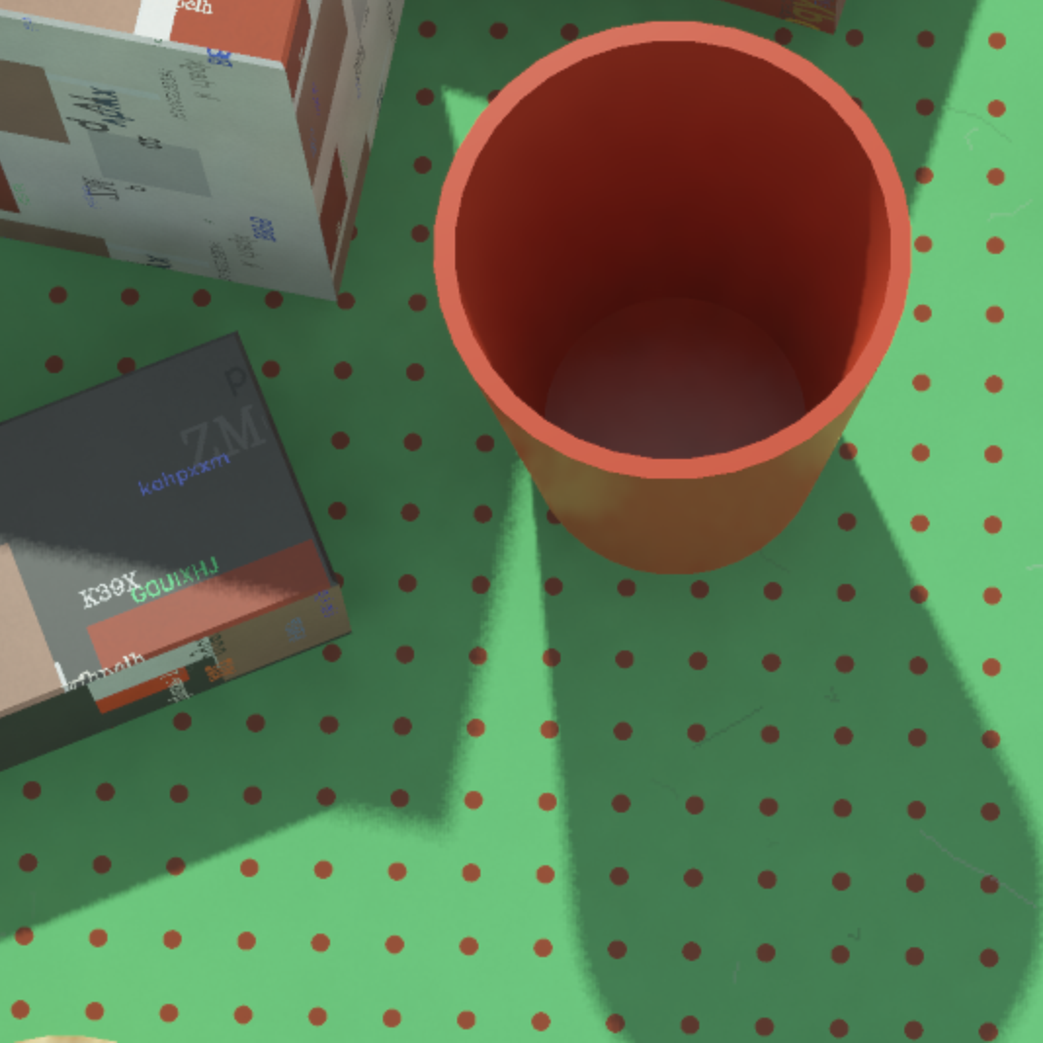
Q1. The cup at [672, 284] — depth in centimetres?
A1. about 90.4 centimeters

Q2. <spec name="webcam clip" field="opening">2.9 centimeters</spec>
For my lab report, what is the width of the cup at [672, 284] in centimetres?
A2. about 6.9 centimeters

